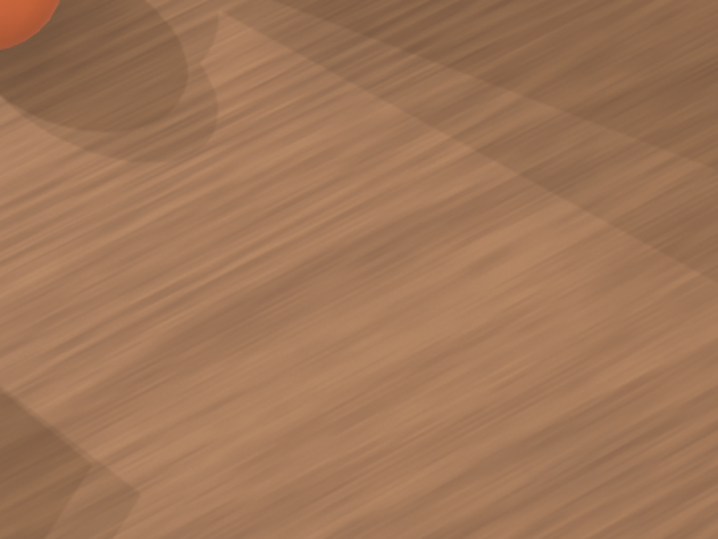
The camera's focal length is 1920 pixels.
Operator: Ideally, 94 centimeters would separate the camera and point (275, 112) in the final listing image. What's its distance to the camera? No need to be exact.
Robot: Point (275, 112) has a depth from the camera of 79 centimeters.
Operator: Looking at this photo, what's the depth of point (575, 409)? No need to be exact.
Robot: The depth of point (575, 409) is 76 centimeters.
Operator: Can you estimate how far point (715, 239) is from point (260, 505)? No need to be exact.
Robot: Taking depth into account, point (260, 505) and point (715, 239) are 21 centimeters apart.
